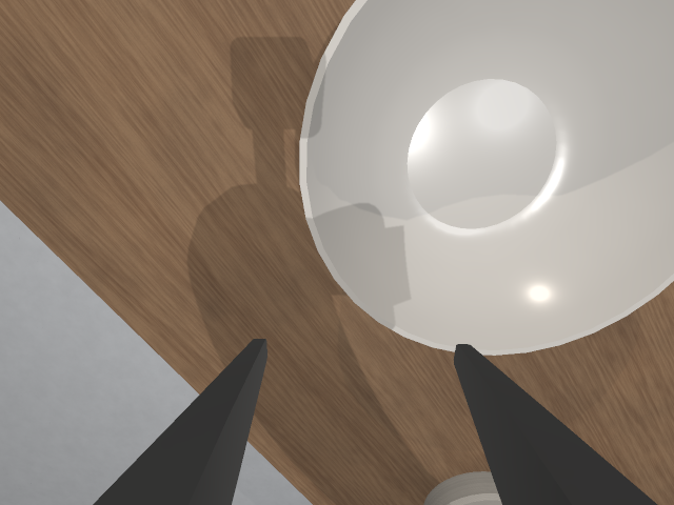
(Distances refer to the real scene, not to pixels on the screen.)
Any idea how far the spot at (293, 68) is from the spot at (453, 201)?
109 mm
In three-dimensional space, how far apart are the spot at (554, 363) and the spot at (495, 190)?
132 mm
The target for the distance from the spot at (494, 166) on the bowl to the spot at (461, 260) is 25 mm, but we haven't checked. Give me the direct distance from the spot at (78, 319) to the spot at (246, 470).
825 mm
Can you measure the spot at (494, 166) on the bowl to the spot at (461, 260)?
53 mm
